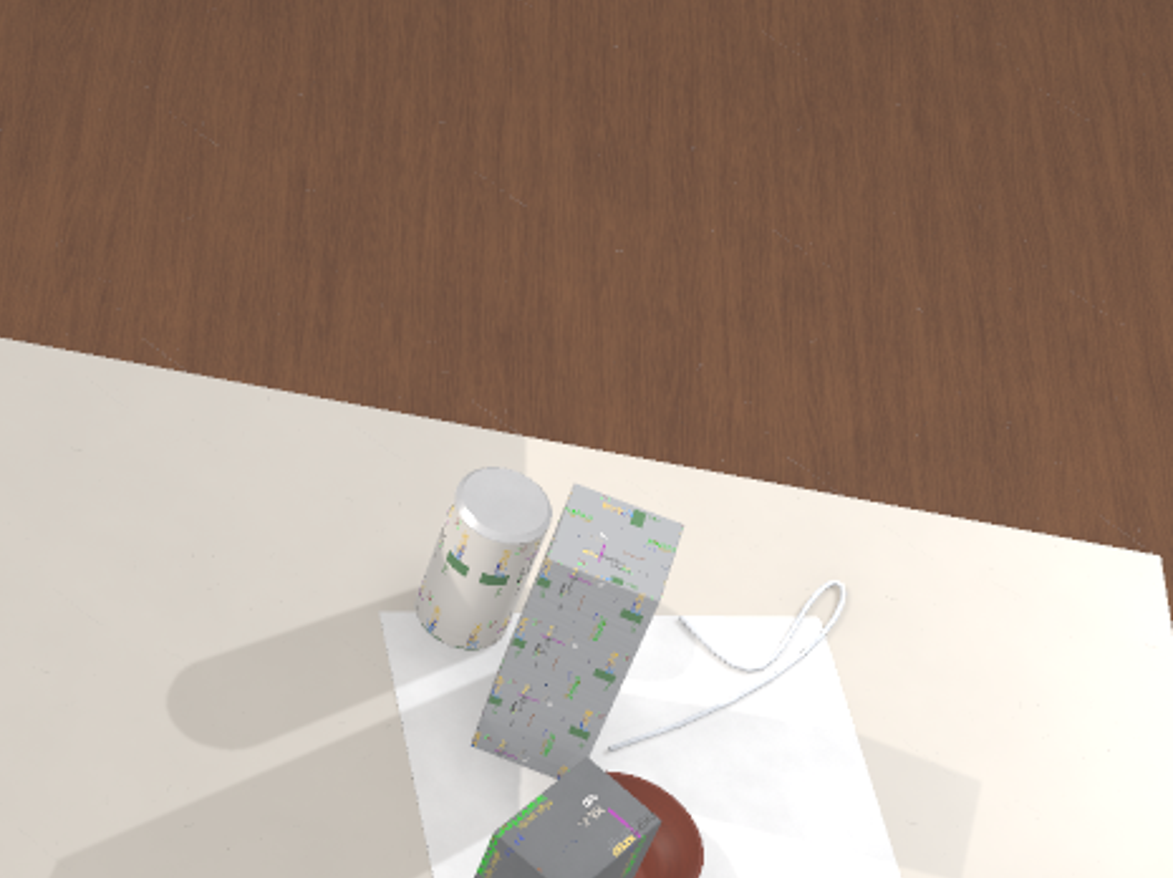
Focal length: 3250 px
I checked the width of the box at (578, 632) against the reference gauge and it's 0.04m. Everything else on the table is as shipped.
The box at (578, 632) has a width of 0.04m.
